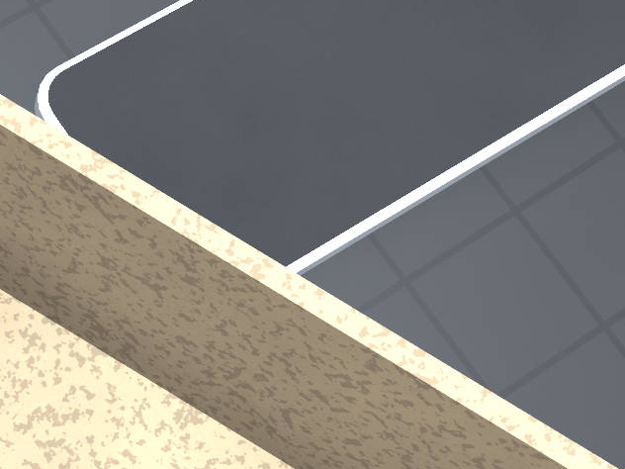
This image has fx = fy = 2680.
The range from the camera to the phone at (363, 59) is 61 centimeters.
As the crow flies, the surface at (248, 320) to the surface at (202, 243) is 2 centimeters.
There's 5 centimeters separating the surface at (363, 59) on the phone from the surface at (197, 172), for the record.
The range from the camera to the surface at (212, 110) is 60 centimeters.
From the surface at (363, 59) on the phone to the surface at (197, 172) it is 5 centimeters.
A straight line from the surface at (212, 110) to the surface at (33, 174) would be 8 centimeters long.
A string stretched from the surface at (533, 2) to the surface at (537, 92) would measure 2 centimeters.
